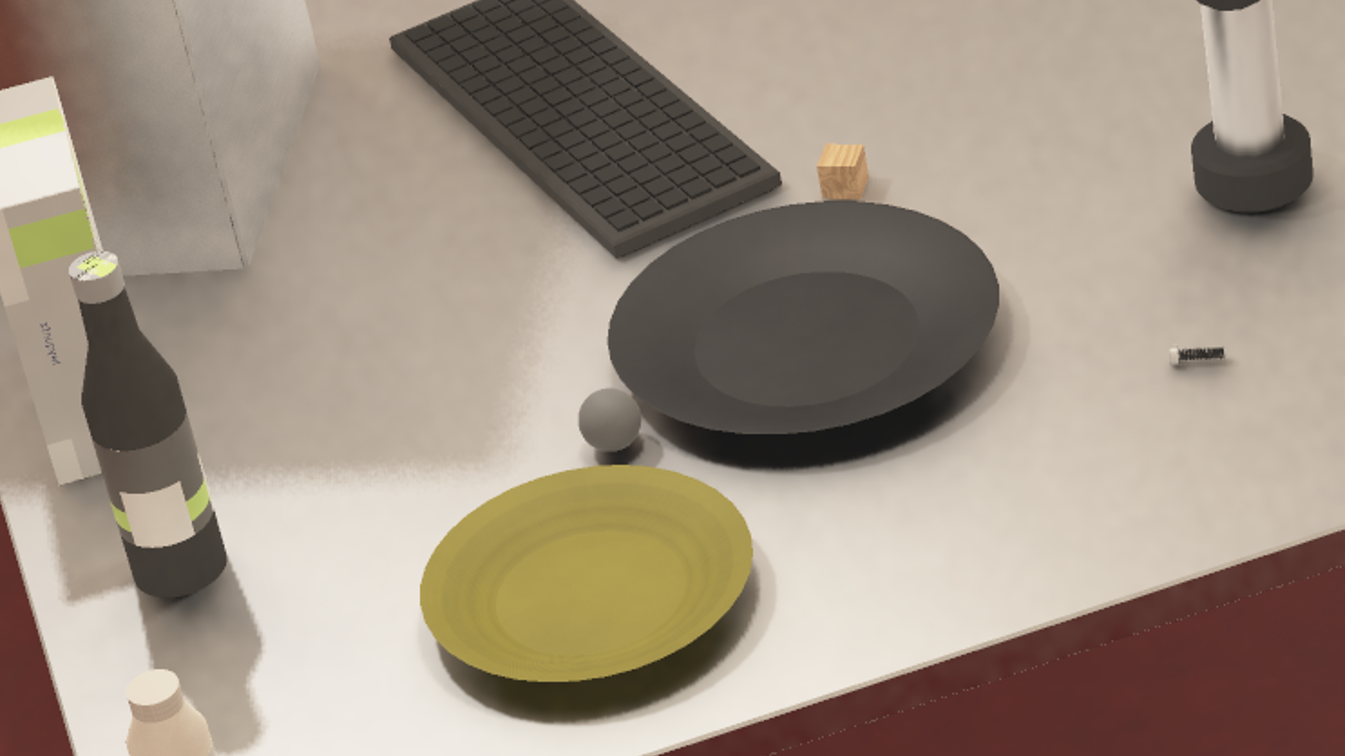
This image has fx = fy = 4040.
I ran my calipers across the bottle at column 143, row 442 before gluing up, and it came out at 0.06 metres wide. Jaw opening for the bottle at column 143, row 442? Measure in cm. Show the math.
True span ≈ 6.0 cm (from the question)
So the width is 6.0 cm.
